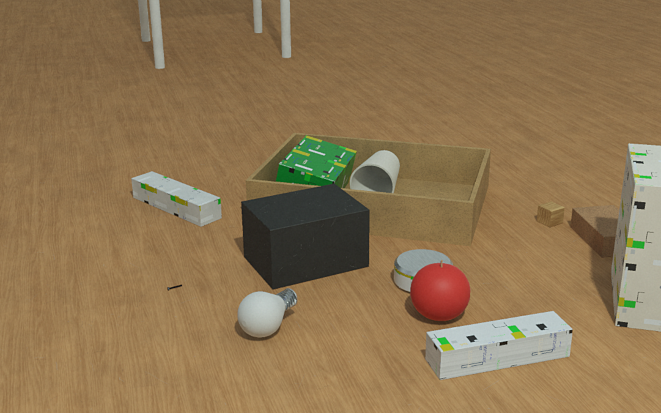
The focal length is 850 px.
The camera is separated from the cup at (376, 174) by 158 centimeters.
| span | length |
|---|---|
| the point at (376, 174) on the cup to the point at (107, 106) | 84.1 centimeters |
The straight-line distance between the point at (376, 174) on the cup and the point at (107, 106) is 84.1 centimeters.
